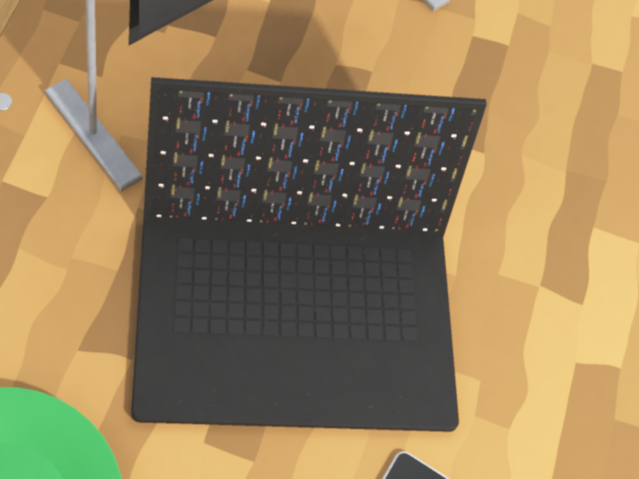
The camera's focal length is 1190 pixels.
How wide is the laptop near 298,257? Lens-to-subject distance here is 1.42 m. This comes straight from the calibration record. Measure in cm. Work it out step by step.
Distance from the camera = 142.0 cm (your figure)
Edge pixels: (141, 249), (445, 267)
Size in pixels = √((445 − 141)² + (267 − 249)²) = 305 px
Real size = distance from the camera × size in pixels ÷ focal length = 142.0 × 305 ÷ 1190 = 36.4 cm
